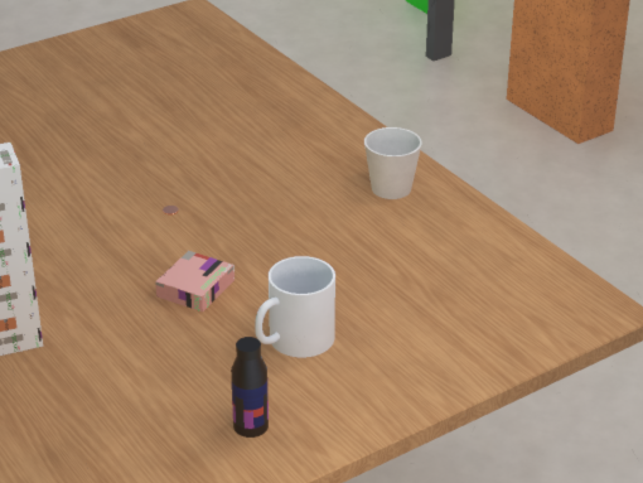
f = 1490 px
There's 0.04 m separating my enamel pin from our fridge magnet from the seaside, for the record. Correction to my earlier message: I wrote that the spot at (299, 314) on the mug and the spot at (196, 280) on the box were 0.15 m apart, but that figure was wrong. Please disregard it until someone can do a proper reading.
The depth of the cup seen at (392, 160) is 2.23 m.
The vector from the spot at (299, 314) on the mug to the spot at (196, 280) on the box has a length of 0.2 m.
